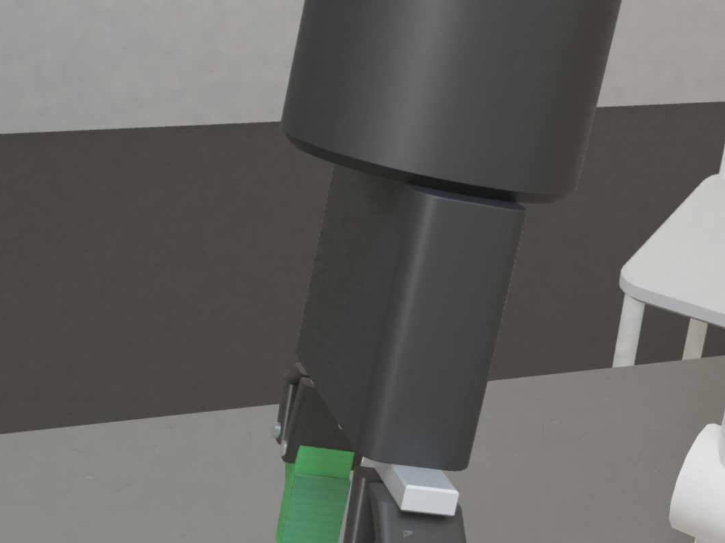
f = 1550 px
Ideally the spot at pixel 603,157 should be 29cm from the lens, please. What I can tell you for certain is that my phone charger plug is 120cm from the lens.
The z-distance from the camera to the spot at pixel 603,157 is 350cm.
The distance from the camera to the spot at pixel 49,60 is 334cm.
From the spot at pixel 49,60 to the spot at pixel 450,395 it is 311cm.
